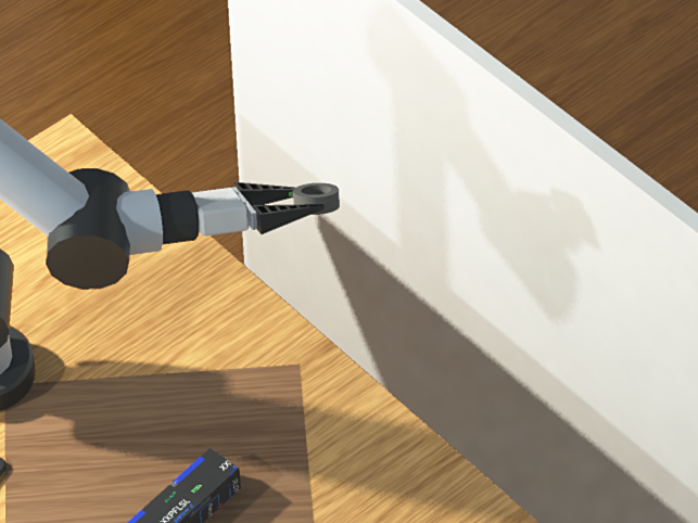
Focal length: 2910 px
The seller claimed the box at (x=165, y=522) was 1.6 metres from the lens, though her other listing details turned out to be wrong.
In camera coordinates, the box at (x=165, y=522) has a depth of 3.09 metres.
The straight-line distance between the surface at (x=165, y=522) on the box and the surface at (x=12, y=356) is 0.29 metres.
